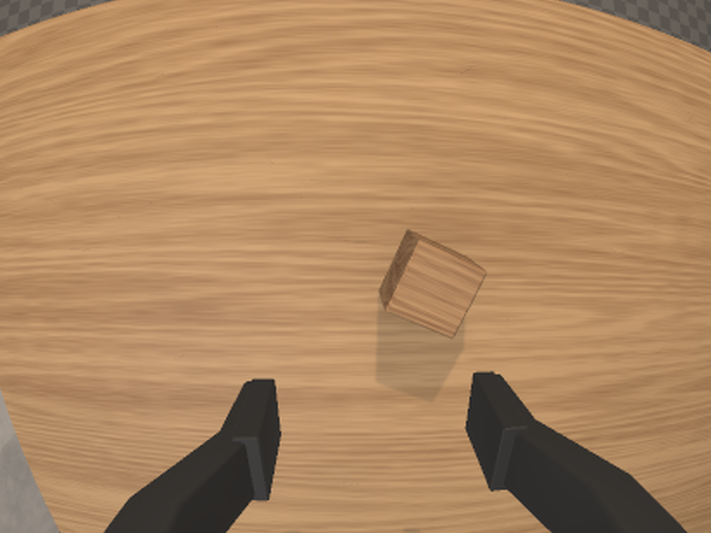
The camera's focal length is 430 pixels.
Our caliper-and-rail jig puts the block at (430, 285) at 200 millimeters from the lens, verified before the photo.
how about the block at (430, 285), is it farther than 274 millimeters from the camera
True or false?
False
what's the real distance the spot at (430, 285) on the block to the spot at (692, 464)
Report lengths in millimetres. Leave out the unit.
343
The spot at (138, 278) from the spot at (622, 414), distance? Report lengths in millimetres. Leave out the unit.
344
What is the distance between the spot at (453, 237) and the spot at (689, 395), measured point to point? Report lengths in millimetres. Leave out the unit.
251
